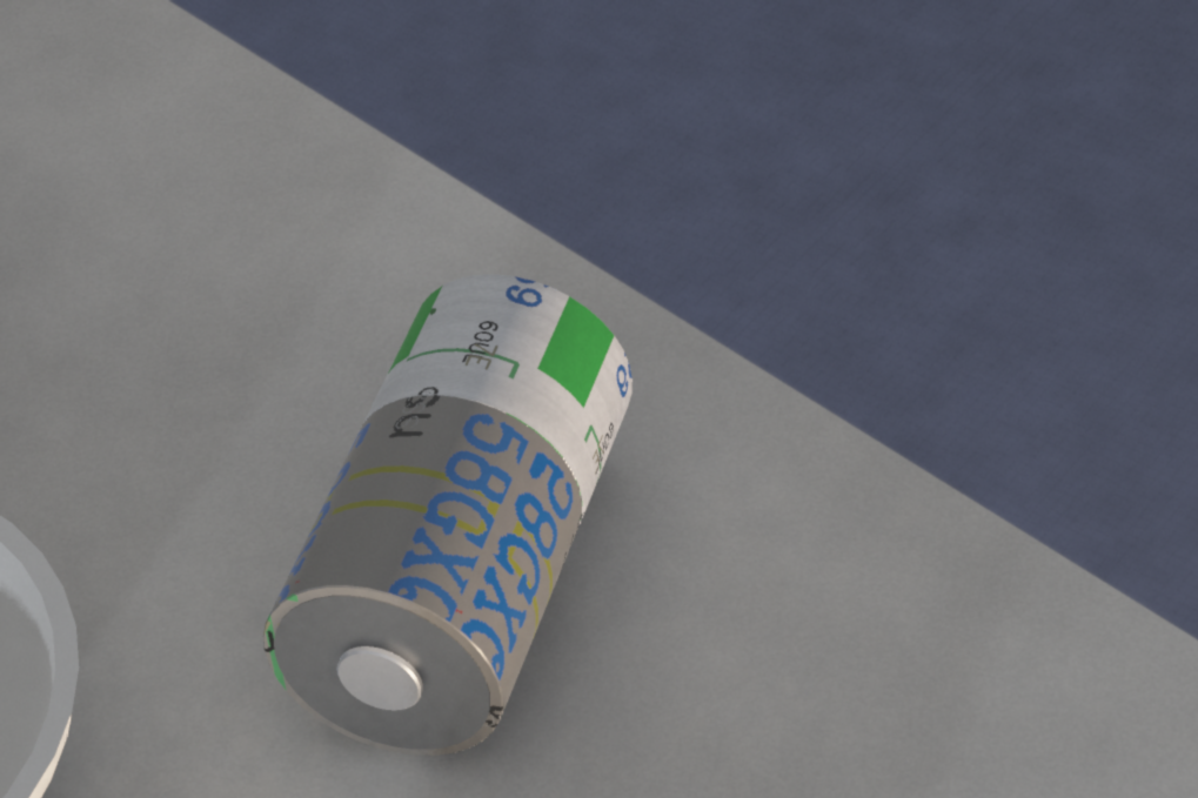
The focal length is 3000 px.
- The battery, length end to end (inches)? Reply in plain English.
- The span of the battery along its longest direction is 2.7 inches.
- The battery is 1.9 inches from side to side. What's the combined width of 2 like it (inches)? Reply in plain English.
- That comes to 3.8 inches.
